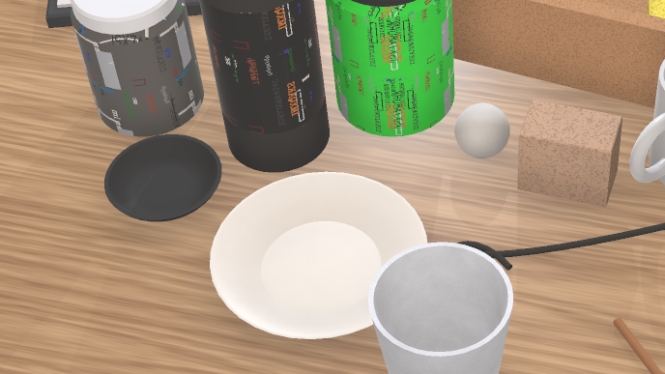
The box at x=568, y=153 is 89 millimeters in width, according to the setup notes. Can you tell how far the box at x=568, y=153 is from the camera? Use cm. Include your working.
Real span ≈ 8.9 cm (as stated)
Edge pixels: (518, 142), (618, 162)
Span in the image = √((618 − 518)² + (162 − 142)²) = 102 px
Focal length ≈ 1390 px
Depth = focal length × real span ÷ span in the image = 1390 × 8.9 ÷ 102 = 121.3 cm
